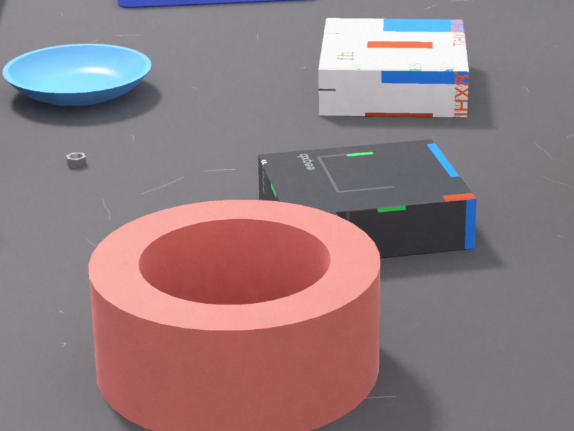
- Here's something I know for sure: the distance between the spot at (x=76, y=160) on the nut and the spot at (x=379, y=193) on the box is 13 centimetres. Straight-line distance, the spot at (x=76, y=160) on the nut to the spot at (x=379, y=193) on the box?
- 13 centimetres
